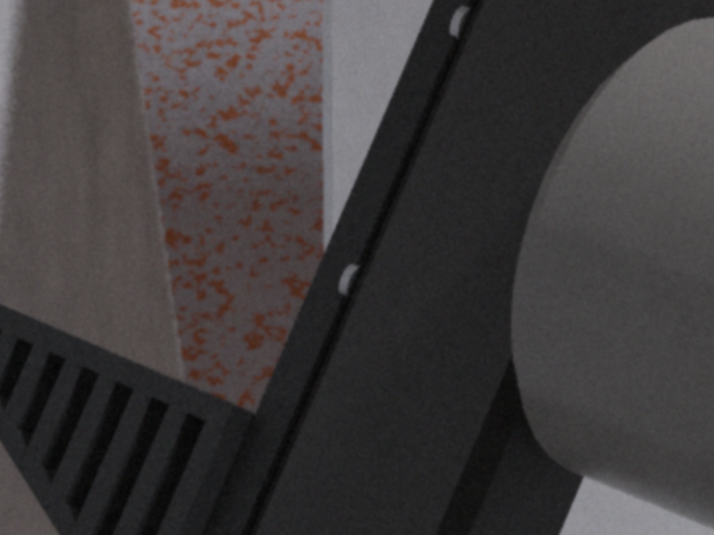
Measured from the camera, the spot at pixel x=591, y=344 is 10.9in away.
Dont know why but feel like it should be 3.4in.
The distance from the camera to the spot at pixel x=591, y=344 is 10.9in.
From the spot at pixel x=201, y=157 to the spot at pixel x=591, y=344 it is 60.1in.
